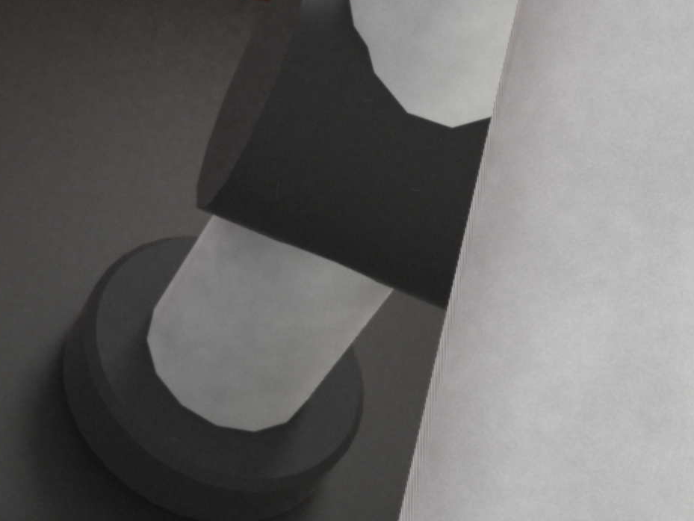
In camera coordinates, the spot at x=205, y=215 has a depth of 89cm.
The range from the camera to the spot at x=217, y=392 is 76cm.
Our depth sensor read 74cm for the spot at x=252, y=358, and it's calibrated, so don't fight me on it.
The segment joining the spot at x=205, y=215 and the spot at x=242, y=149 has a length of 24cm.
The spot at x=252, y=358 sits 74cm from the camera.
